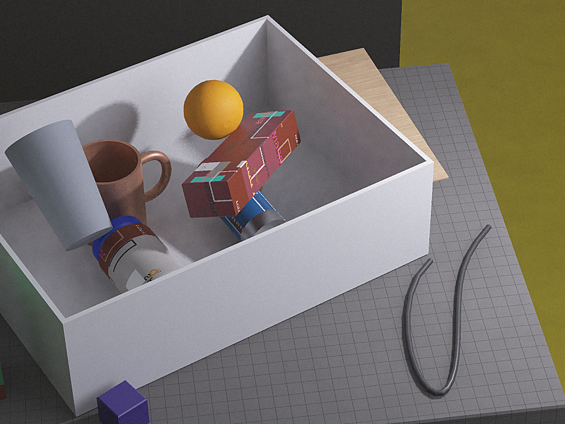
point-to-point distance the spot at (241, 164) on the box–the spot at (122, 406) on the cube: 0.9 feet.
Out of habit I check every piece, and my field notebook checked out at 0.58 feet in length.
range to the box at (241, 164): 5.2 feet.
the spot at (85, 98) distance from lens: 5.6 feet.
